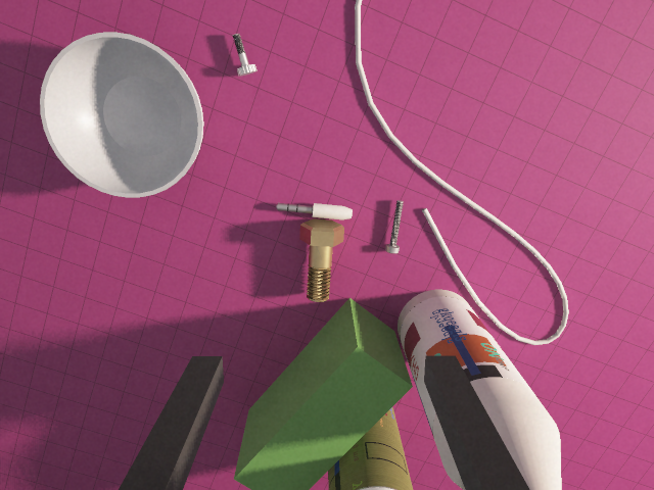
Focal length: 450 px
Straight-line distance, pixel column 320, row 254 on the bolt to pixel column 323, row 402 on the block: 11.3cm.
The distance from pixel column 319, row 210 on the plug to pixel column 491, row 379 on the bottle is 17.8cm.
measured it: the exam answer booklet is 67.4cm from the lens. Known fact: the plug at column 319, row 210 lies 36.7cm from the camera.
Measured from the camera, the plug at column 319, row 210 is 36.7cm away.
